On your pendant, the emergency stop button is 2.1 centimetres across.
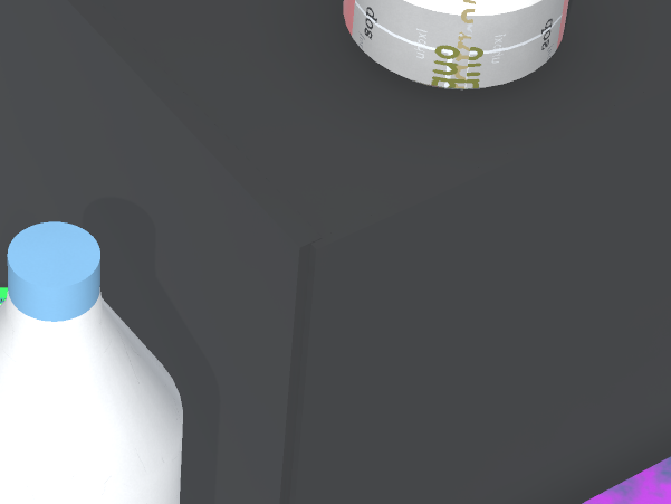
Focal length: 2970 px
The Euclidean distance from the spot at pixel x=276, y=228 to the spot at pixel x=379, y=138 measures 6.1 centimetres.
